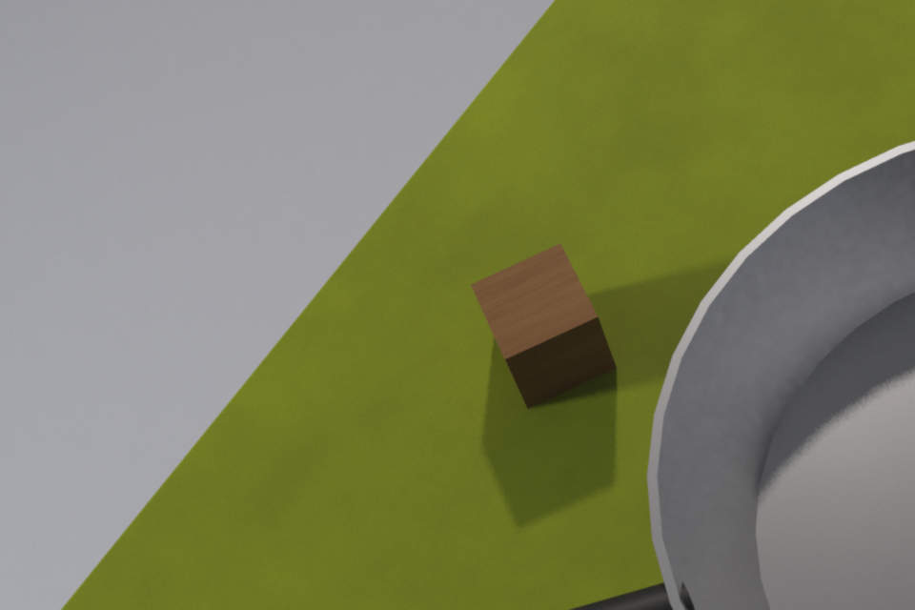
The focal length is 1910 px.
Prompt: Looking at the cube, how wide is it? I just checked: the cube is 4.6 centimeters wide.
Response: 4.6 centimeters

